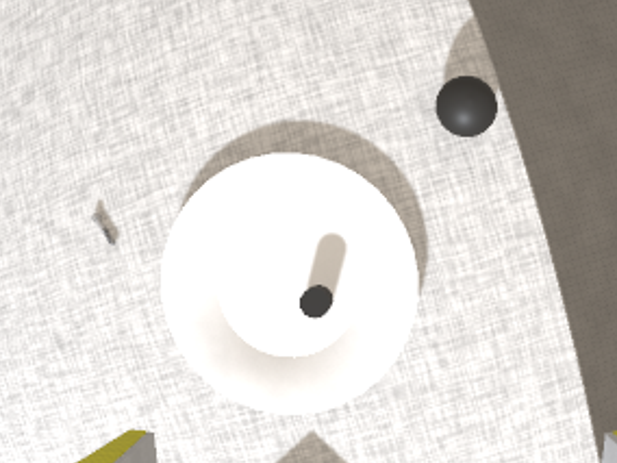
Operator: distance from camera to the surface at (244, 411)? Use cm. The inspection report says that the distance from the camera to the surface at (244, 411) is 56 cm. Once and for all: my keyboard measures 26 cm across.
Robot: 56 cm
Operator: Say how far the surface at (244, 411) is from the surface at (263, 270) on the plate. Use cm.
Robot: about 15 cm
